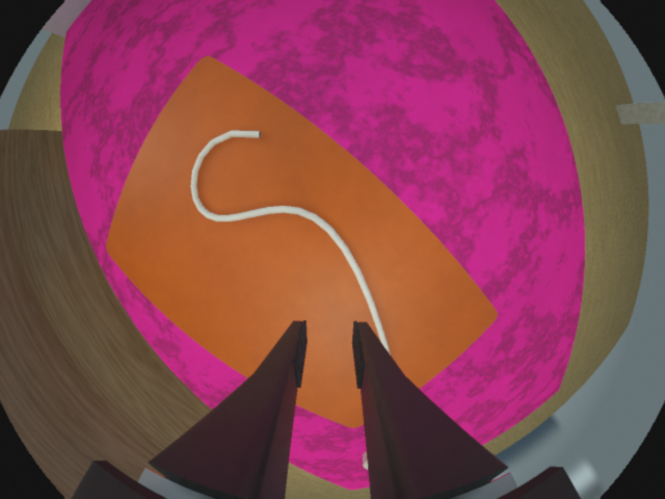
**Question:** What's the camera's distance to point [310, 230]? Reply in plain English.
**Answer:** 0.155 m from the camera.

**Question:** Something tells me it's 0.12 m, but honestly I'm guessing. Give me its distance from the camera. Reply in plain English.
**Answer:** Roughly 0.155 m.

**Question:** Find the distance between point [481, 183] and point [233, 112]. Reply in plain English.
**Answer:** My estimate is 0.194 m.

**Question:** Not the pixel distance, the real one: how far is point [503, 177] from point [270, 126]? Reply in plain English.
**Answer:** 0.186 m

